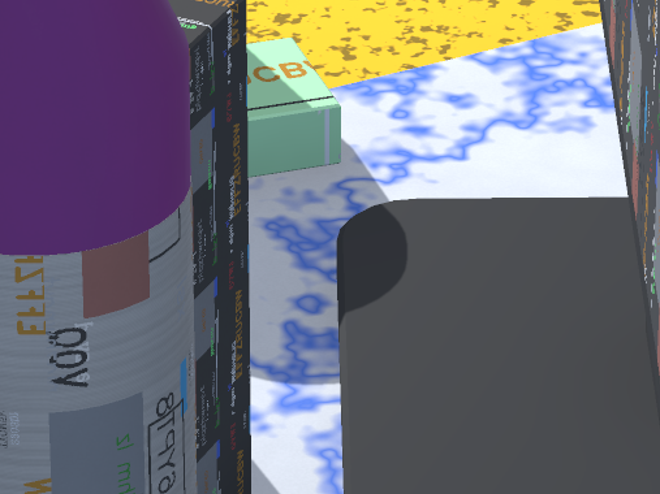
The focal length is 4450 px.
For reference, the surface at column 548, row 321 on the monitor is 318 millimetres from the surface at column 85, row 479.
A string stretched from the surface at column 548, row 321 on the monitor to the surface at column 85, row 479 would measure 318 millimetres.
